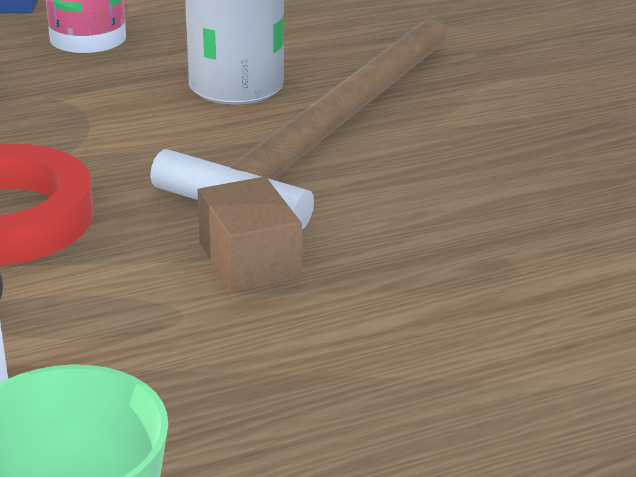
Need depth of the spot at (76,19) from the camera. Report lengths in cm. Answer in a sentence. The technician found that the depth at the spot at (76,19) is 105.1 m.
105.1 m can't be right. It looks like about 105.1 centimetres.
